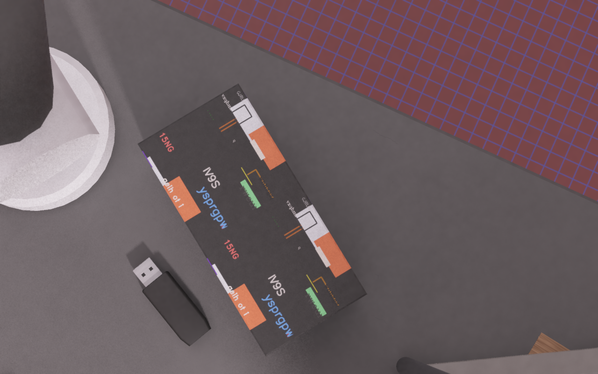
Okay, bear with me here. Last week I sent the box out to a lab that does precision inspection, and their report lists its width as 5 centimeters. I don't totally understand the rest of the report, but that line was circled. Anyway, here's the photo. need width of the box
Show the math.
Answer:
Physical size ≈ 5.0 cm (as stated)
Answer: 5.0 cm
